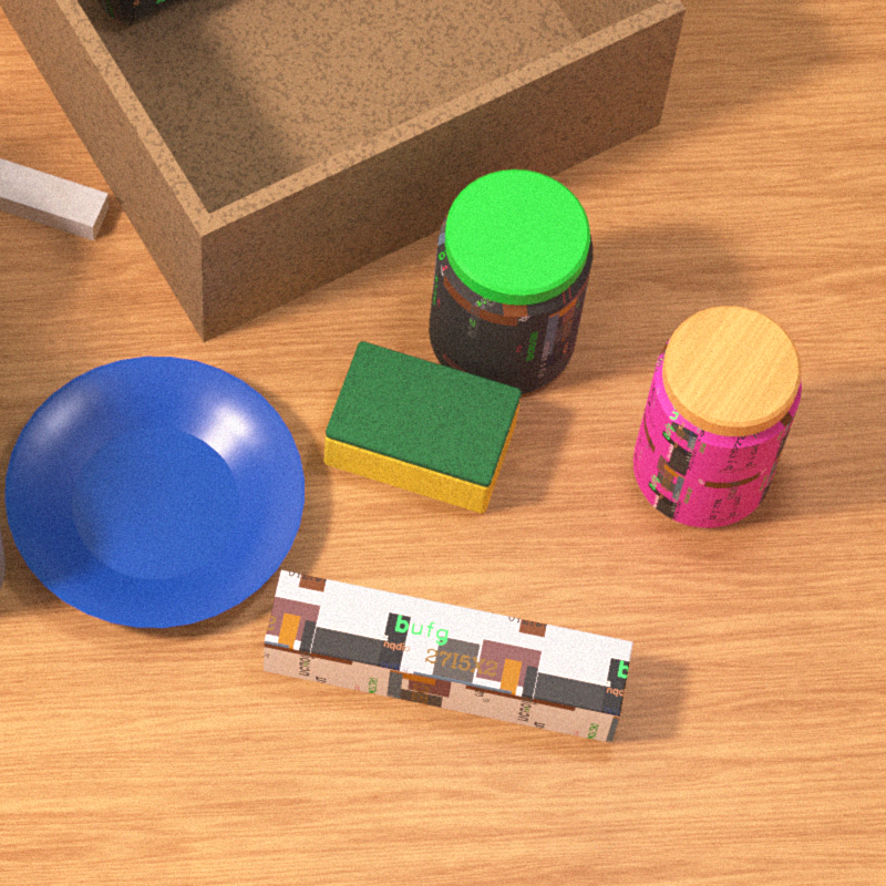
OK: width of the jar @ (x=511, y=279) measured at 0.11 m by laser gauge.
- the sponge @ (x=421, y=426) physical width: 0.13 m.
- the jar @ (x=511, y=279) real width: 0.11 m.
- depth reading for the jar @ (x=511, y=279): 2.21 m.
